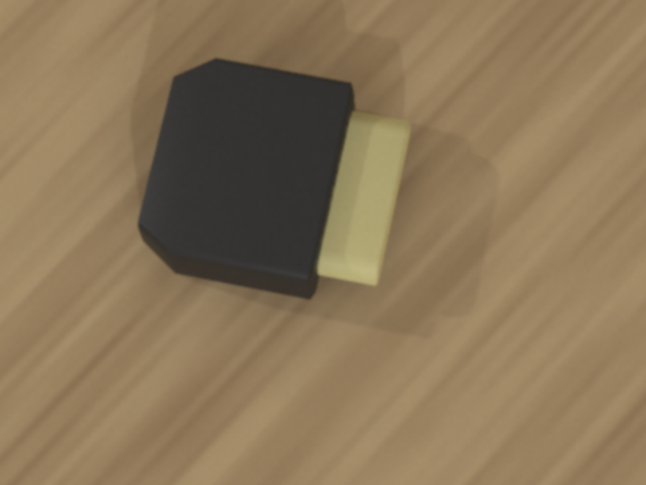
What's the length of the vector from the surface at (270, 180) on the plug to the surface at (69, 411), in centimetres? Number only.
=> 4.8
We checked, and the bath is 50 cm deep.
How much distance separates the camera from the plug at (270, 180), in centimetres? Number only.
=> 37.9
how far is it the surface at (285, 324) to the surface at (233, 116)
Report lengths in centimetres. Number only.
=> 3.4
